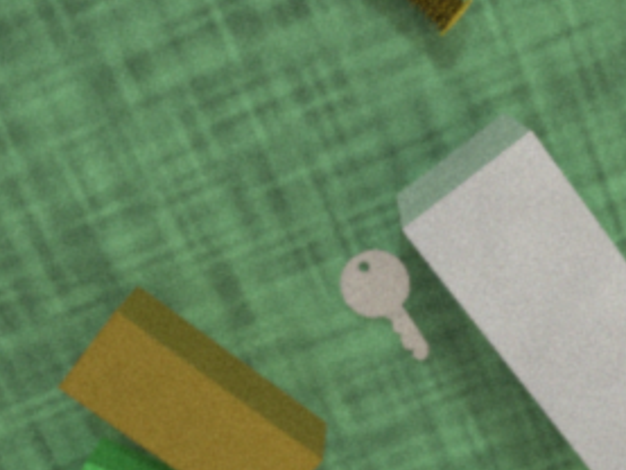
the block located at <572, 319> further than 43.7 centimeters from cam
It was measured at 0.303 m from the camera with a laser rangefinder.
nope
